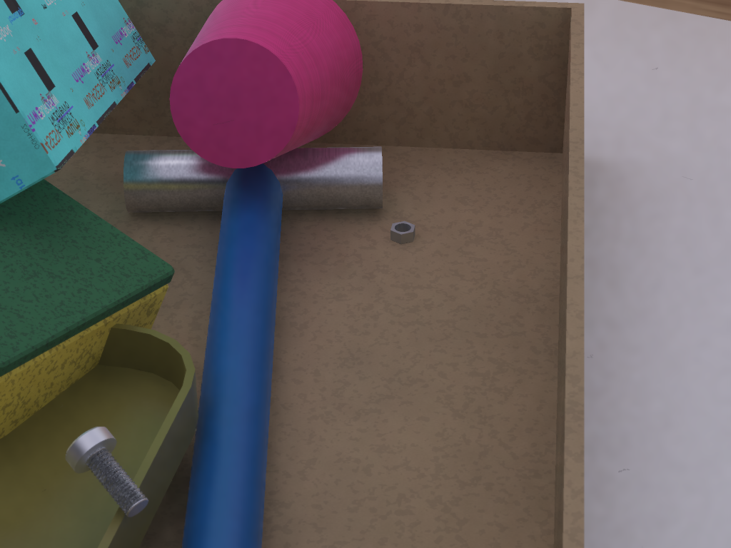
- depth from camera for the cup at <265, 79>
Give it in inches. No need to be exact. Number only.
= 25
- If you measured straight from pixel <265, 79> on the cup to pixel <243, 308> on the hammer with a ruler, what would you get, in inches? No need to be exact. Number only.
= 4
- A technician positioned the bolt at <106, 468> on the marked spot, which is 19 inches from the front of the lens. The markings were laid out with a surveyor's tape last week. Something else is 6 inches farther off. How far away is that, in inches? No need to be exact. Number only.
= 25
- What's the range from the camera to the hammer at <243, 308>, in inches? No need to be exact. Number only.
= 24
